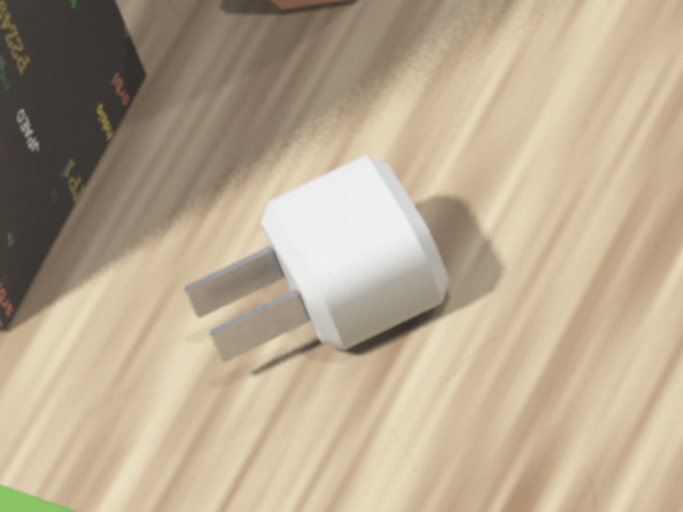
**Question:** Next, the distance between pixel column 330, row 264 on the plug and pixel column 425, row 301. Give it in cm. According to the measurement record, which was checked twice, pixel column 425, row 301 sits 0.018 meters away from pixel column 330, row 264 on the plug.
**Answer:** 1.8 centimetres

